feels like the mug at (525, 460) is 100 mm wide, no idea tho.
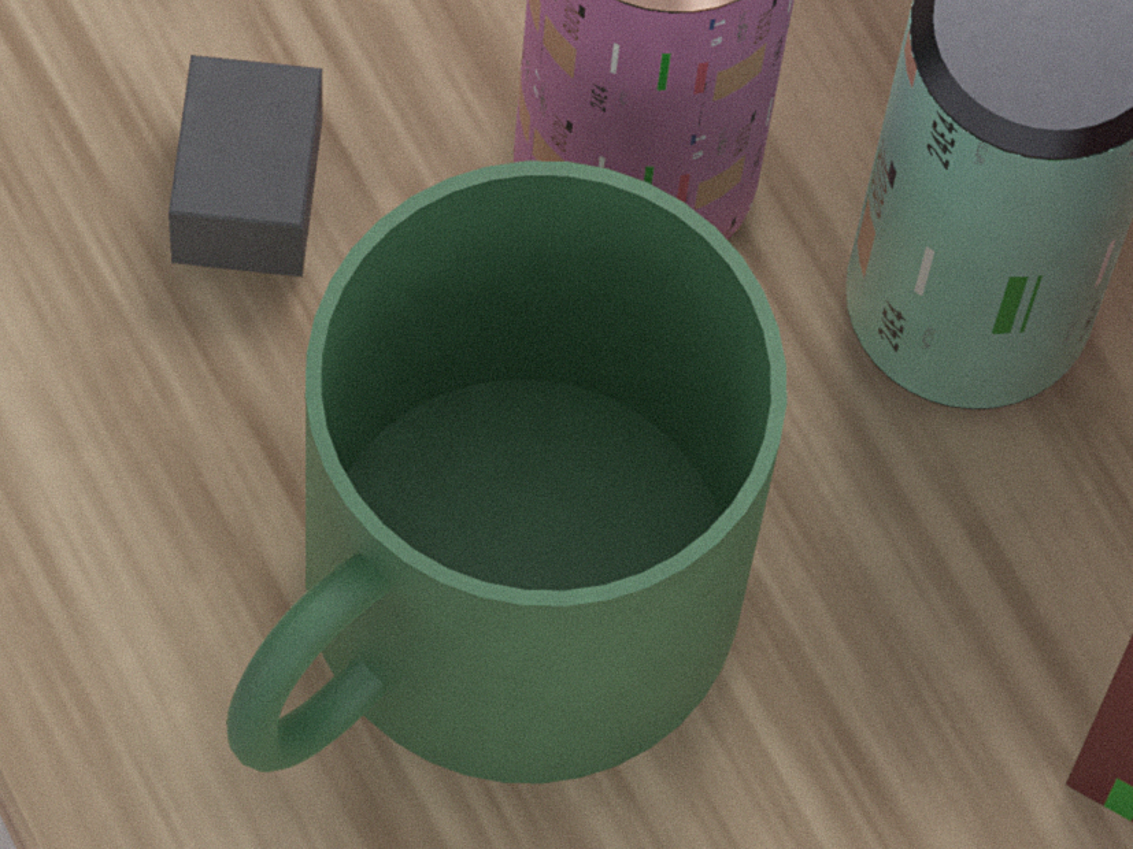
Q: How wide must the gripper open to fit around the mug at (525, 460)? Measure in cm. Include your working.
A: Depth: about 96.0 cm
Endpoints: (306, 442), (757, 541)
Span in the image = sqrt((757 - 306)^2 + (541 - 442)^2) = 462 px
Focal length: about 5040 px
True span = depth * span in the image / focal length = 96.0 * 462 / 5040 = 8.8 cm
